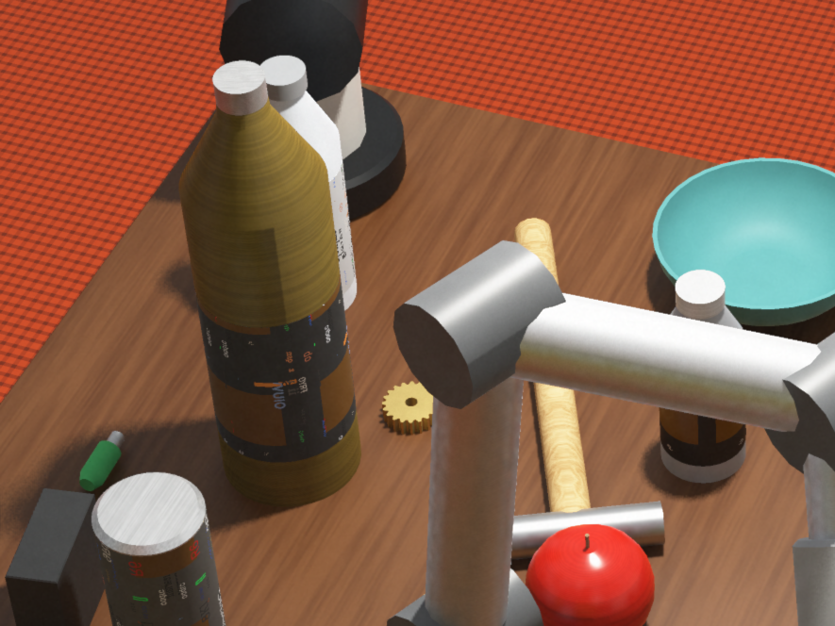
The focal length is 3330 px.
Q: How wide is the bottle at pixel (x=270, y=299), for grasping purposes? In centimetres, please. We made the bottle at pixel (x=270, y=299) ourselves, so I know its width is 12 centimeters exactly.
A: 12 cm
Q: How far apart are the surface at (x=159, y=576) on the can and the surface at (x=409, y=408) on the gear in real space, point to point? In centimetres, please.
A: 37 cm
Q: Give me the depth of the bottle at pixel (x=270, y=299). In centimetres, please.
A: 273 cm
